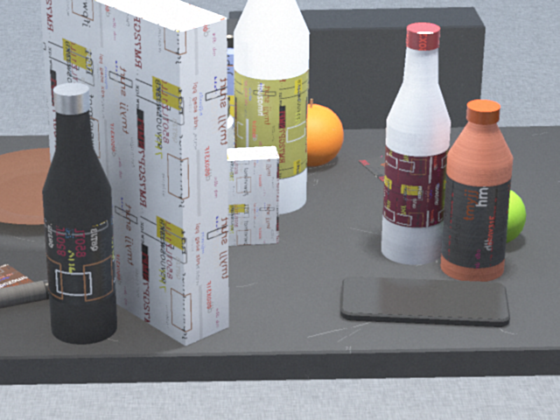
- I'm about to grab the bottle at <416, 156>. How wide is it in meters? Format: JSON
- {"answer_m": 0.06}
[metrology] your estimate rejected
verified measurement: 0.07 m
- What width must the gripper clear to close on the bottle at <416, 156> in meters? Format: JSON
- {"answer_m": 0.07}
